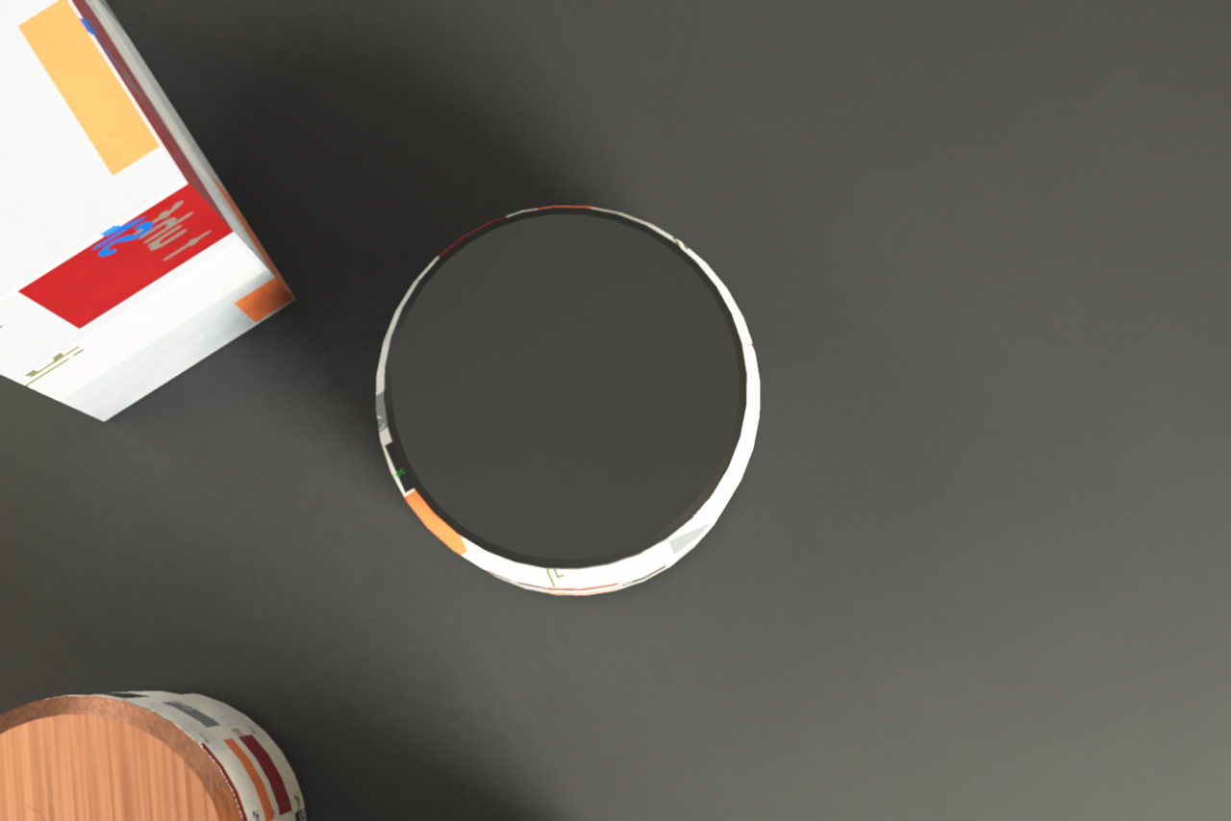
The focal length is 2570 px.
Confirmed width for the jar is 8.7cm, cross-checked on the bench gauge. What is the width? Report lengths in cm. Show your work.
Actual size = 8.7 cm, as given
There's nothing to calculate: the width is 8.7 cm.
